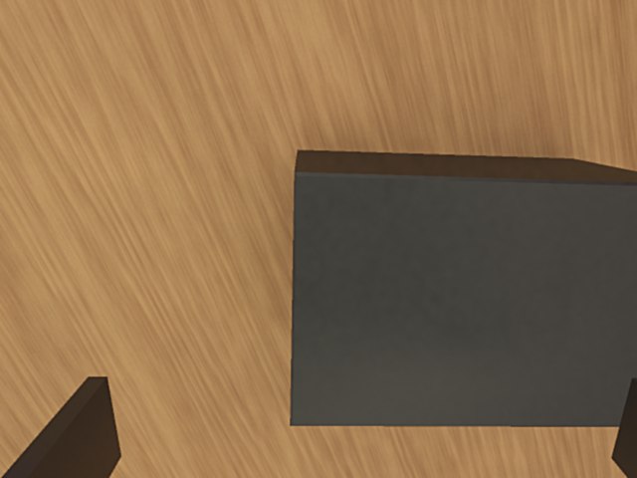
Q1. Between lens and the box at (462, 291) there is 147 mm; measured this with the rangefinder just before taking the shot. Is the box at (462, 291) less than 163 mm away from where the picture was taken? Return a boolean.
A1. True

